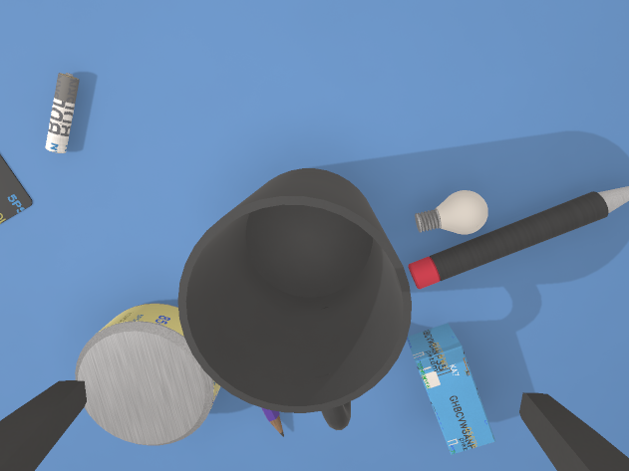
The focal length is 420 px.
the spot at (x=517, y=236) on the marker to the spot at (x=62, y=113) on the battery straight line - 268mm
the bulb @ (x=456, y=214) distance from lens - 228mm
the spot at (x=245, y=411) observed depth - 289mm
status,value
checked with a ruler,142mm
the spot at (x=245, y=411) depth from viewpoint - 142mm
